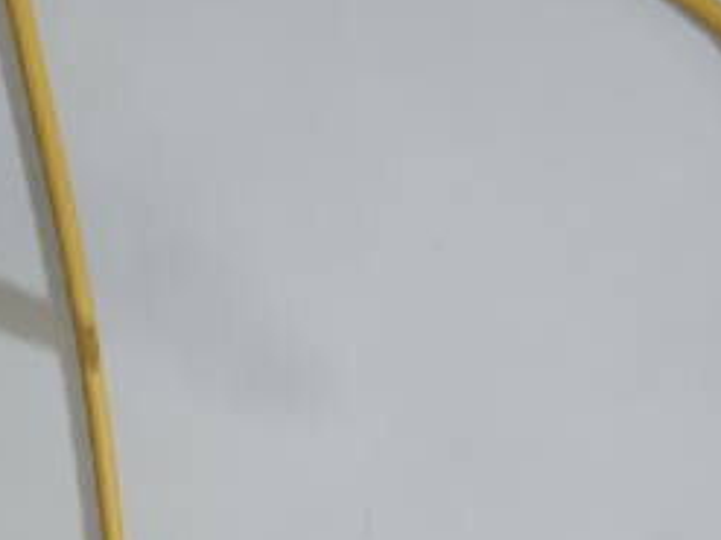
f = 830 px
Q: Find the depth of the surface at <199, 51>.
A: 6.9 inches.
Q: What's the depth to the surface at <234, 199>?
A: 7.1 inches.
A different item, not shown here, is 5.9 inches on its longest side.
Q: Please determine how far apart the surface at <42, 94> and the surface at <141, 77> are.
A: 0.8 inches.
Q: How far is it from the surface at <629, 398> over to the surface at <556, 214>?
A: 1.9 inches.
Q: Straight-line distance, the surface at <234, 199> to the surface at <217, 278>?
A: 0.7 inches.
